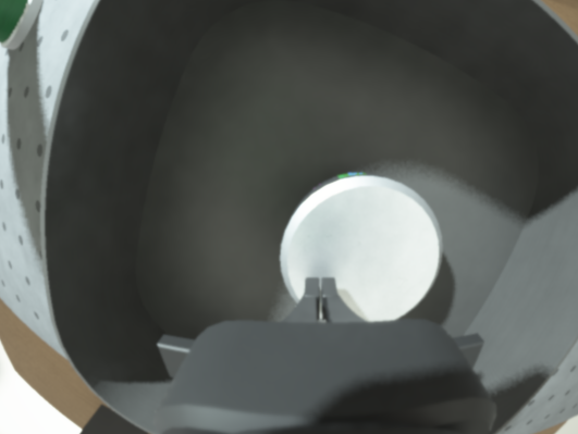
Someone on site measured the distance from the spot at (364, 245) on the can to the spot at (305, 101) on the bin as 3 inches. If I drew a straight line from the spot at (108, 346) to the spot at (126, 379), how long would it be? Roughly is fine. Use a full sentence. The vector from the spot at (108, 346) to the spot at (126, 379) has a length of 1 inch.
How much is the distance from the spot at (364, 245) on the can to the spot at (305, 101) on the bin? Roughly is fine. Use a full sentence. The Euclidean distance from the spot at (364, 245) on the can to the spot at (305, 101) on the bin measures 3 inches.
